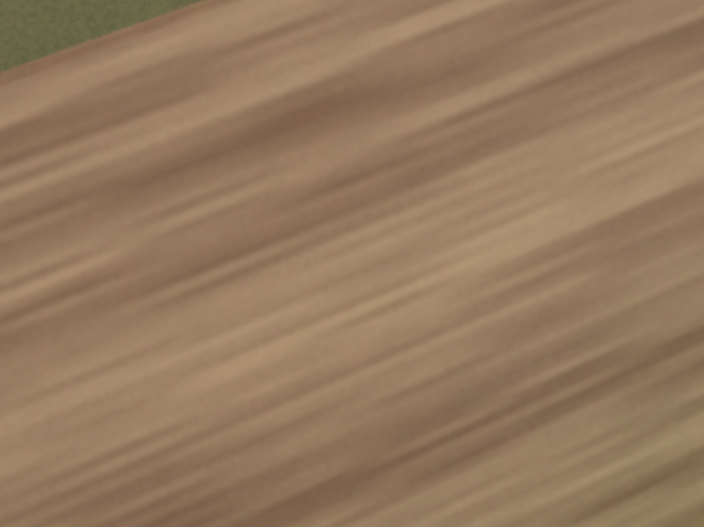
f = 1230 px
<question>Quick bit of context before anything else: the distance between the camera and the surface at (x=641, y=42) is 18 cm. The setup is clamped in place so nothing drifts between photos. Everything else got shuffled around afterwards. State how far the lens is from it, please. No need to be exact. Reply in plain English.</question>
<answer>The depth at the surface at (x=641, y=42) is 18 cm.</answer>
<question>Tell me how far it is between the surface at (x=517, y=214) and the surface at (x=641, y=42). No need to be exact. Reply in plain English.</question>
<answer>In the real scene, the surface at (x=517, y=214) and the surface at (x=641, y=42) are separated by 3 cm, point to point.</answer>
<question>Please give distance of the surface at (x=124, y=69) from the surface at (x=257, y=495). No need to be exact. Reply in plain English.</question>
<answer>The vector from the surface at (x=124, y=69) to the surface at (x=257, y=495) has a length of 6 cm.</answer>
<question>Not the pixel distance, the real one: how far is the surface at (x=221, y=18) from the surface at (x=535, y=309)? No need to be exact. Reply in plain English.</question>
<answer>Measured in 3D, the distance from the surface at (x=221, y=18) to the surface at (x=535, y=309) is 6 cm.</answer>
